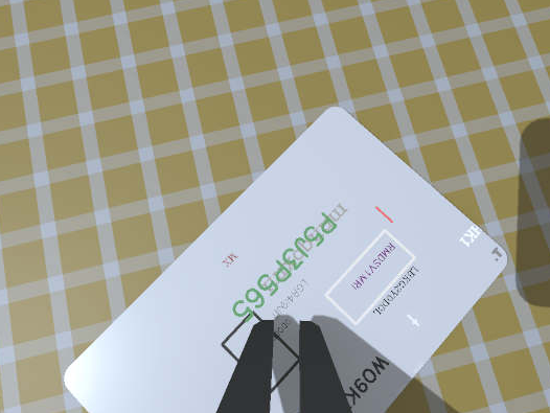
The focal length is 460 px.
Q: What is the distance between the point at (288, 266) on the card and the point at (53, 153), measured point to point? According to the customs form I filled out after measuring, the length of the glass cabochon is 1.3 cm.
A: It's about 6.1 cm.
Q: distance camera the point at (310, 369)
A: The depth is 8.5 cm.
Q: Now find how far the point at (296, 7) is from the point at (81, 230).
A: About 7.5 cm apart.
